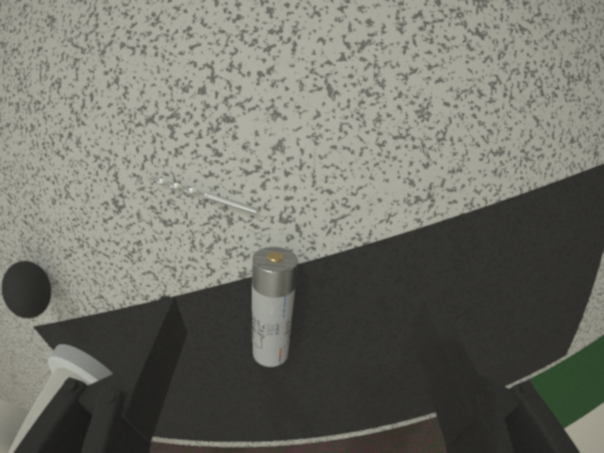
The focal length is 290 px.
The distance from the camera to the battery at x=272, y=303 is 13.2 cm.
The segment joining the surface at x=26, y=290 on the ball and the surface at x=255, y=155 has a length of 18 cm.
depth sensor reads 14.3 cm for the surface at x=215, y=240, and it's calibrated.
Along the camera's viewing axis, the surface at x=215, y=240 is 14.3 cm out.
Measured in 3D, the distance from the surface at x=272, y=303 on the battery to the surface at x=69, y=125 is 14.2 cm.
